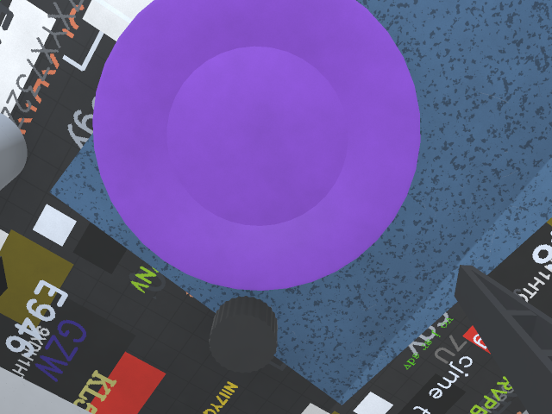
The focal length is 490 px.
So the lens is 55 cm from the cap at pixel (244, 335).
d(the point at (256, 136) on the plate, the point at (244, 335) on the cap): 22.1 cm.
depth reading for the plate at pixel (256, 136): 51.2 cm.
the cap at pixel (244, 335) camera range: 55 cm.
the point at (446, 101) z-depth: 50.4 cm.
